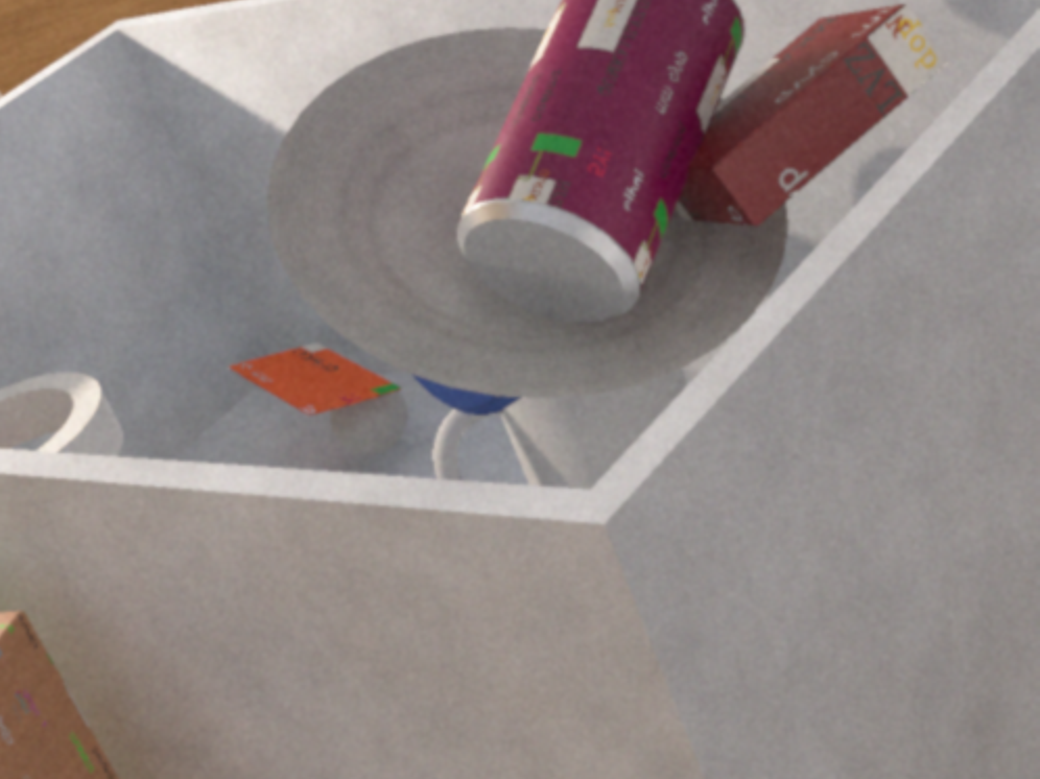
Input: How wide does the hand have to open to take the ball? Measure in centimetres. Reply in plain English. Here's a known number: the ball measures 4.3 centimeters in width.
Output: Edge to edge, the ball spans 4.3 centimeters.
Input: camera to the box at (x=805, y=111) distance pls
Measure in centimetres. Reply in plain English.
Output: The depth of the box at (x=805, y=111) is 78.3 centimeters.
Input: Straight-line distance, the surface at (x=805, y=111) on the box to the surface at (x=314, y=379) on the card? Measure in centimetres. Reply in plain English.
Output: From the surface at (x=805, y=111) on the box to the surface at (x=314, y=379) on the card it is 45.9 centimeters.
